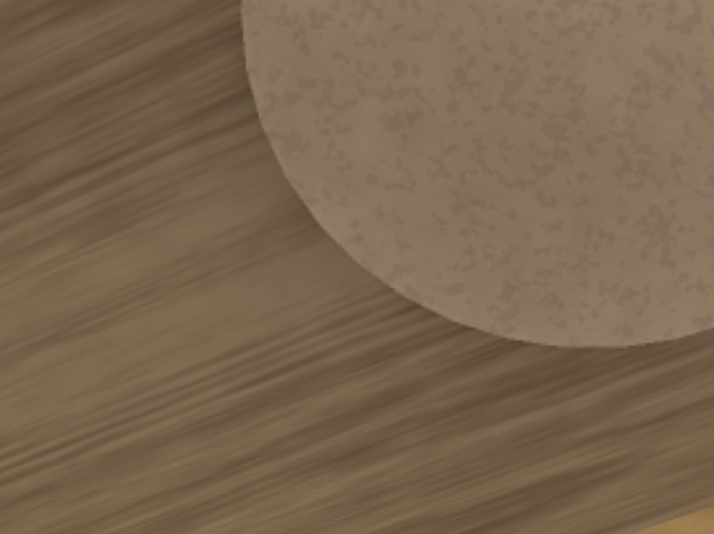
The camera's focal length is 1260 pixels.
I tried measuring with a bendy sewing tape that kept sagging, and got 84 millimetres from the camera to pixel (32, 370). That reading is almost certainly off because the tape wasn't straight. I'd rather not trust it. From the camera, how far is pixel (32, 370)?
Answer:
Approximately 195 millimetres
